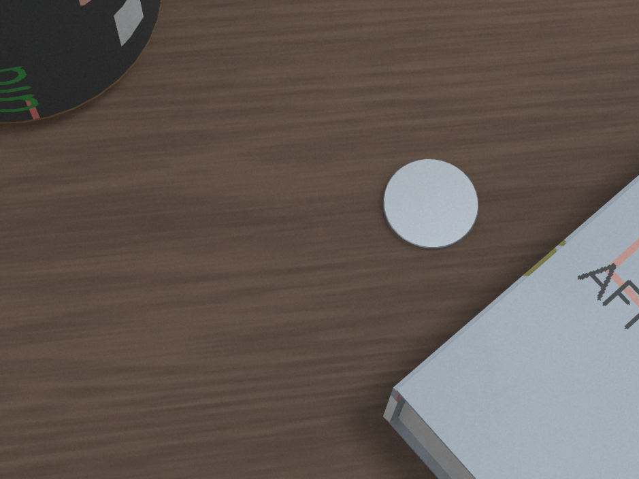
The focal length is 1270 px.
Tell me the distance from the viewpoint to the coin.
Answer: About 0.286 m.
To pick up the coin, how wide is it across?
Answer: About 0.021 m.
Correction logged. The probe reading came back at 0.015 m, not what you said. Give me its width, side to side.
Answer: 0.015 m.
